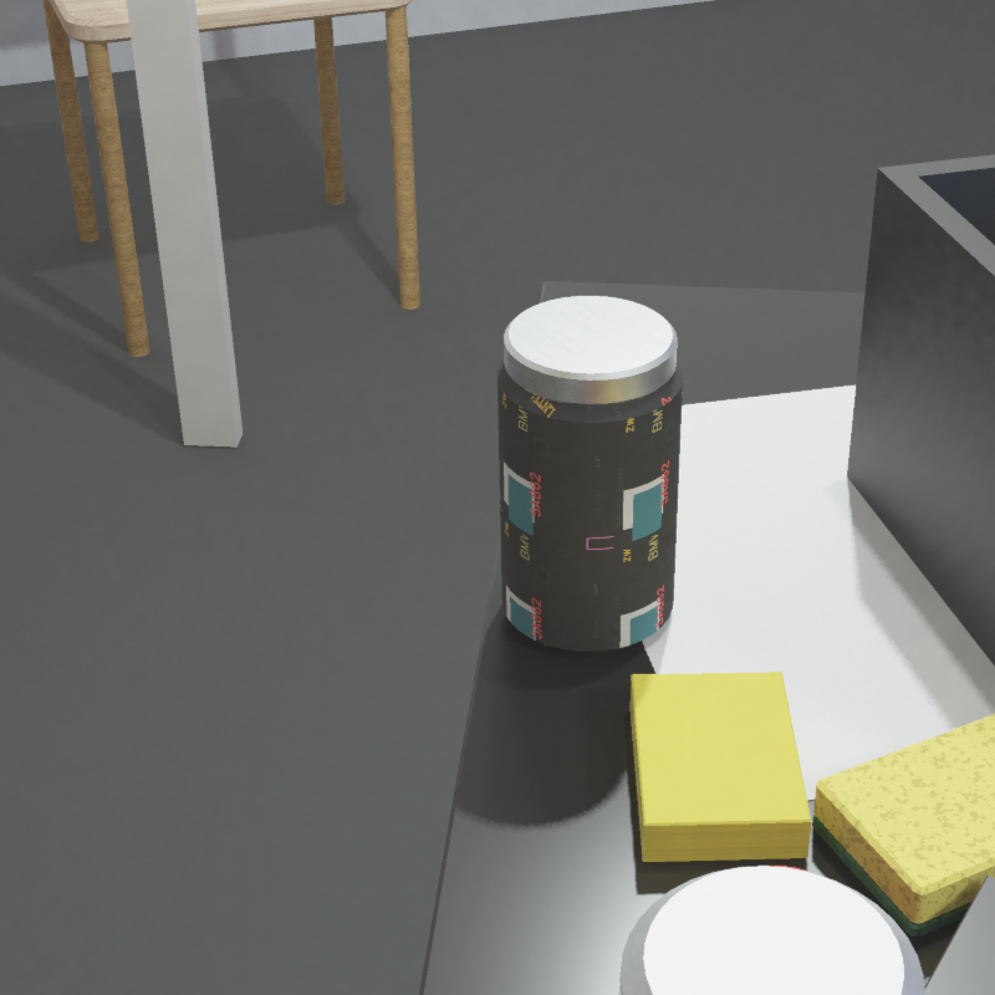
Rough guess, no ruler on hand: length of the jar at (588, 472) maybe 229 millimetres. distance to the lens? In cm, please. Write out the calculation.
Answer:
Actual size ≈ 15.6 cm
Edges: (590, 296), (590, 653)
Apparent size = 653 - 296 = 357 px
Focal length ≈ 1850 px
Depth = focal length * actual size / apparent size = 1850 * 15.6 / 357 = 80.8 cm
